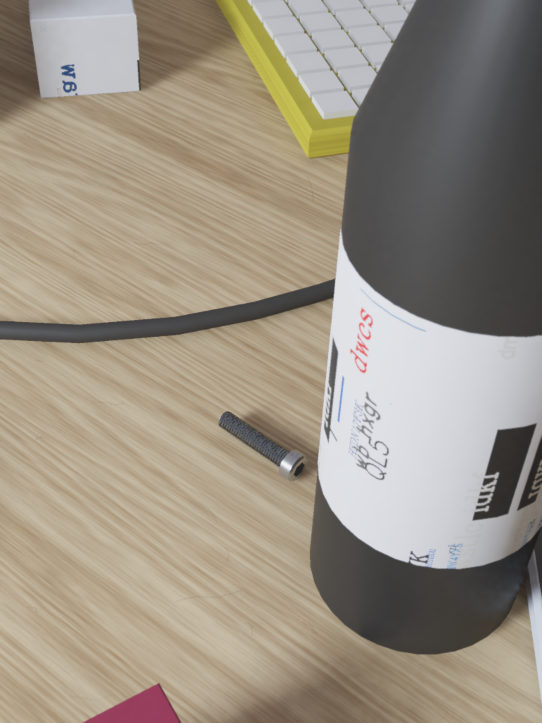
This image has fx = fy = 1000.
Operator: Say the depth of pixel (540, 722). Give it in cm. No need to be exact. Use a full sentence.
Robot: The depth of pixel (540, 722) is 25 cm.
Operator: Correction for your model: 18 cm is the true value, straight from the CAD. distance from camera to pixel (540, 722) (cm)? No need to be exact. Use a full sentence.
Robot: The range from the camera to pixel (540, 722) is 18 cm.
